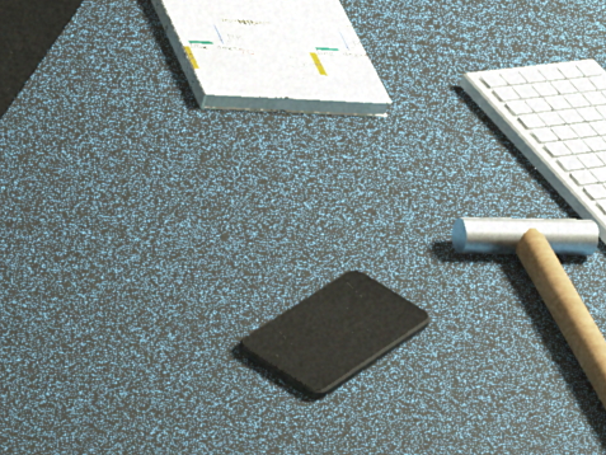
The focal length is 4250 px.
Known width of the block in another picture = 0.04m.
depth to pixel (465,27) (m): 3.45
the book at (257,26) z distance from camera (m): 3.35
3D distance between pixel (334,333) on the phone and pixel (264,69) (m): 0.33
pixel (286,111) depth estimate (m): 3.28
